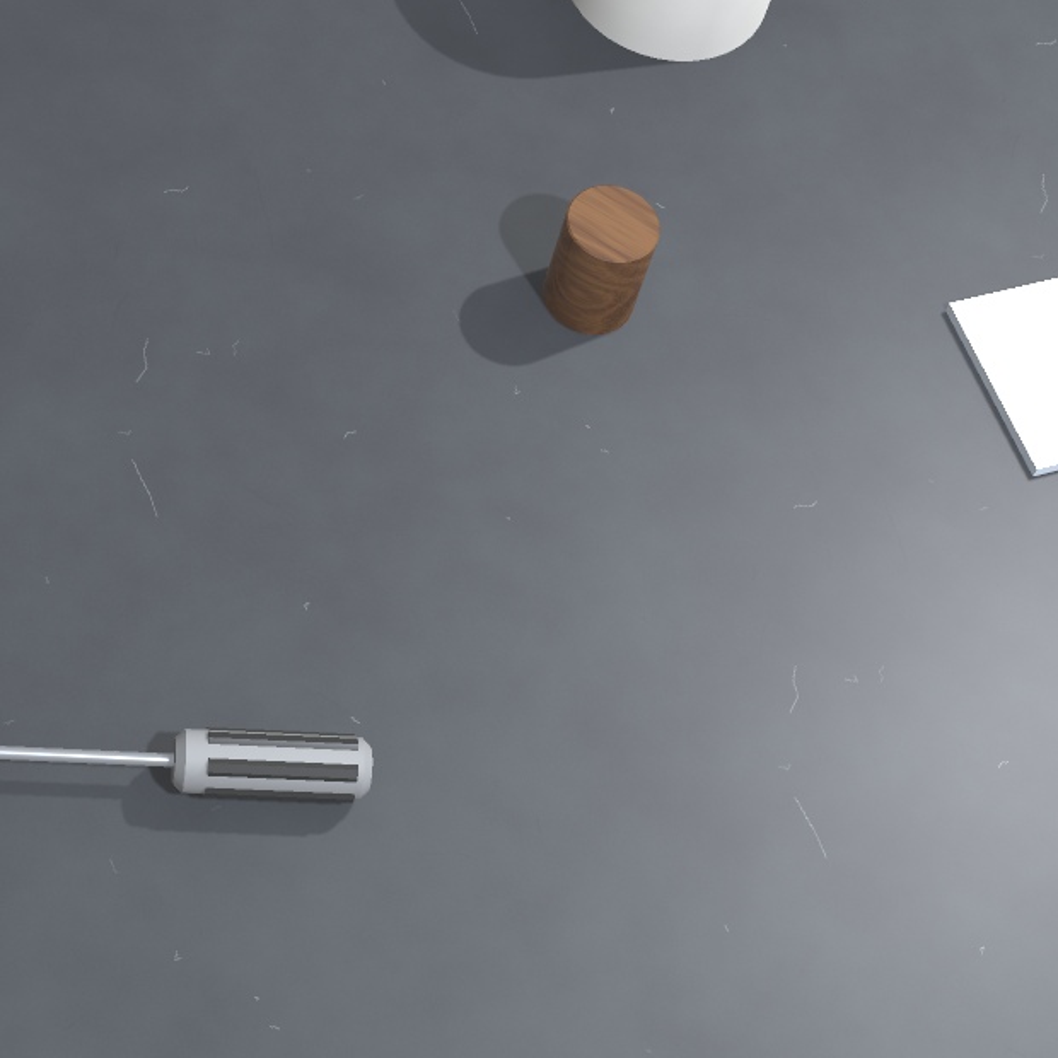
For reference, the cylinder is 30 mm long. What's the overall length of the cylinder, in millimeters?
30 mm.

